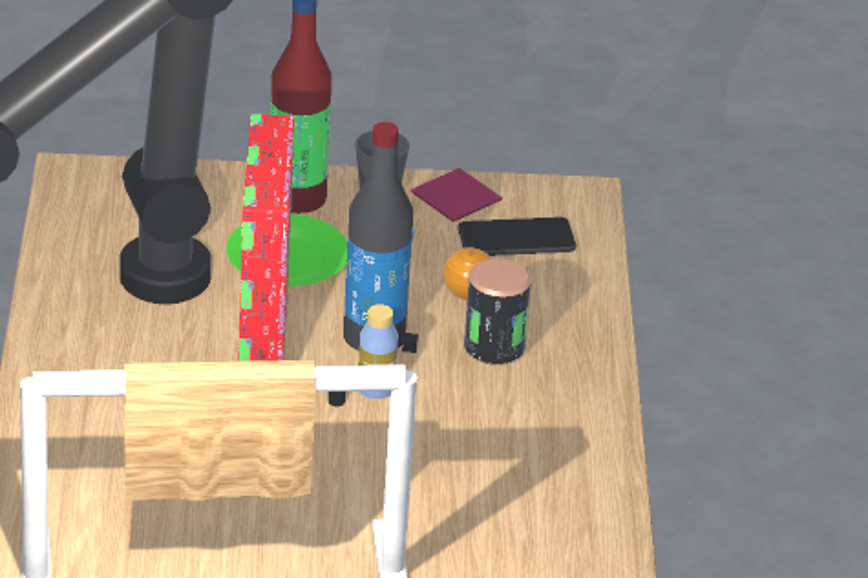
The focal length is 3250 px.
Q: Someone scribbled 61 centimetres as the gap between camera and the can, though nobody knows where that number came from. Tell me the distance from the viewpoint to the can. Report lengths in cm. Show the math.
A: True size ≈ 12.3 cm
Edges: (492, 362), (501, 260)
Size in the image = √((501 − 492)² + (362 − 260)²) = 102 px
Depth = focal length × true size / size in the image = 3250 × 12.3 / 102 = 391.9 cm
